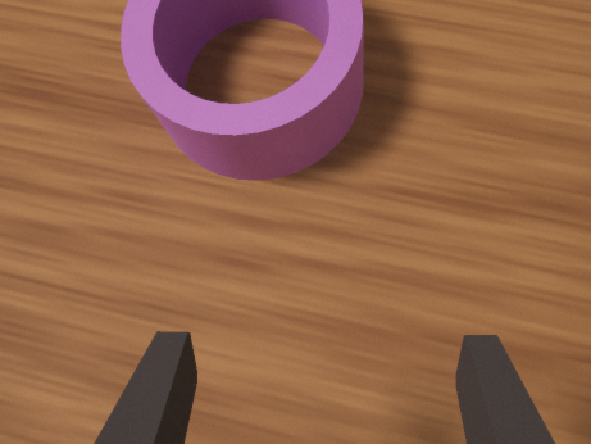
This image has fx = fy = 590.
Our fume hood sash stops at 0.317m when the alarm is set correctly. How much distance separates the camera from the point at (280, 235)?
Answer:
0.274m
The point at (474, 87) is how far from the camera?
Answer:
0.285m
